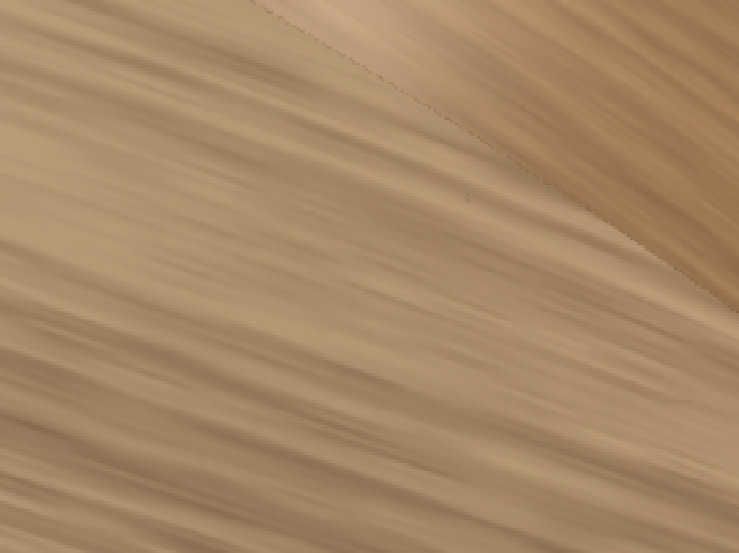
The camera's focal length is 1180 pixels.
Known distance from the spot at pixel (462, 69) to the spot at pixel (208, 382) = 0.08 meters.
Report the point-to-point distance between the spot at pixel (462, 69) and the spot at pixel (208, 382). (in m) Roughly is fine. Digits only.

0.08

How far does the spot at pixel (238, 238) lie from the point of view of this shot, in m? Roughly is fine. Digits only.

0.23

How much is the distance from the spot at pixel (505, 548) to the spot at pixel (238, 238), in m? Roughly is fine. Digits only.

0.08

